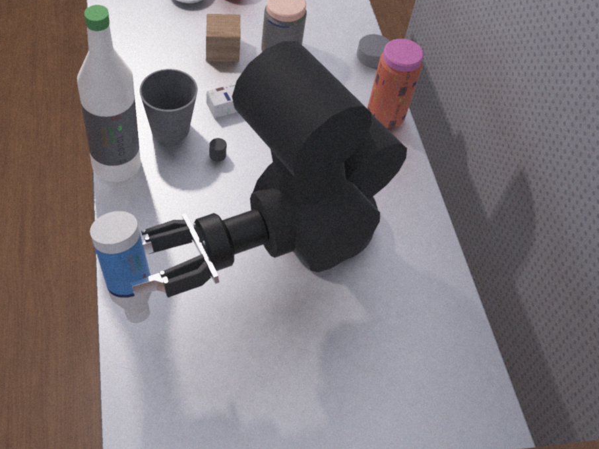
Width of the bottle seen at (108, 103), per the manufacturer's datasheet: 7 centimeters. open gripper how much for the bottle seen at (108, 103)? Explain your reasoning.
Actual size = 7.0 cm (as stated)
So the width is 7.0 cm.
